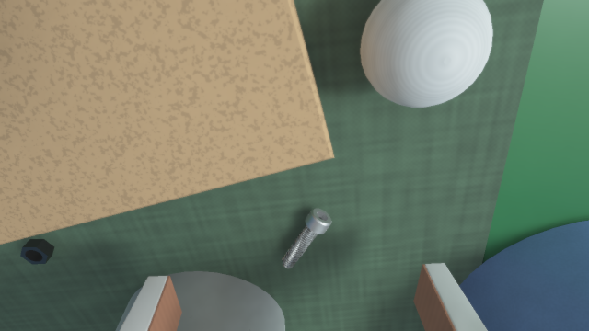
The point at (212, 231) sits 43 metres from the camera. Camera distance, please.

43 metres can't be right. It looks like about 0.137 metres.

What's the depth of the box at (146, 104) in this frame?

~0.069 metres

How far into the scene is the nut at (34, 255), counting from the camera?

~0.139 metres

